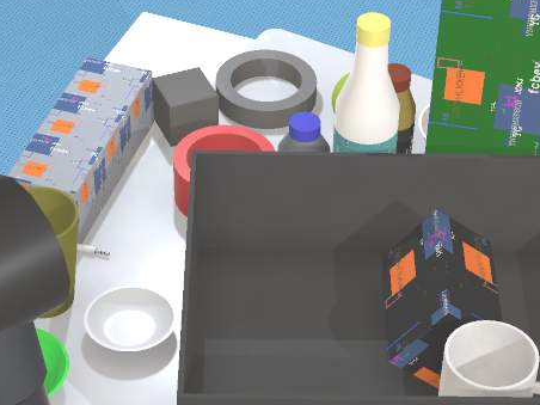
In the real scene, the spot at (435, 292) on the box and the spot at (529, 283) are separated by 0.2 m, point to point.
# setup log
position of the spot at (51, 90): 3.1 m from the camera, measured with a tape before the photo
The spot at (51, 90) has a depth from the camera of 3.1 m.
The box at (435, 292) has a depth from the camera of 1.4 m.
